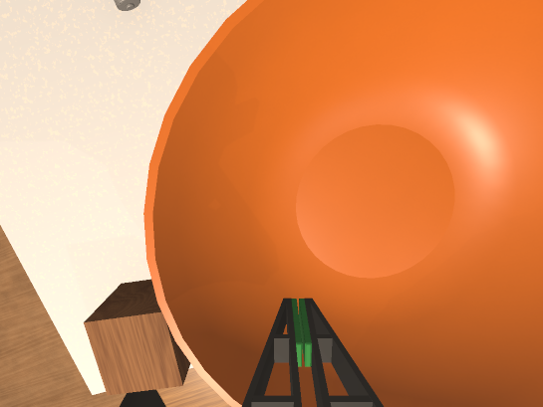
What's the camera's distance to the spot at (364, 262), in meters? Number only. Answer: 0.17
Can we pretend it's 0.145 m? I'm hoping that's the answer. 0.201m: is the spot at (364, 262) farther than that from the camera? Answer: no
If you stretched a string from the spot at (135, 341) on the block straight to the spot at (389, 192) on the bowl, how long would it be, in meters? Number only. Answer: 0.138
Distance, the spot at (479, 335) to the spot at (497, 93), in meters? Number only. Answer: 0.111
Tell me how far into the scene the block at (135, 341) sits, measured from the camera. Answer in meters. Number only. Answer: 0.144
